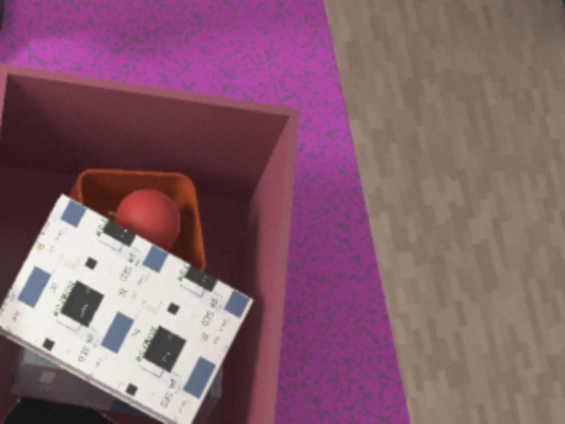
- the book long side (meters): 0.21
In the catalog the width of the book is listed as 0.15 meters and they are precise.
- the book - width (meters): 0.15
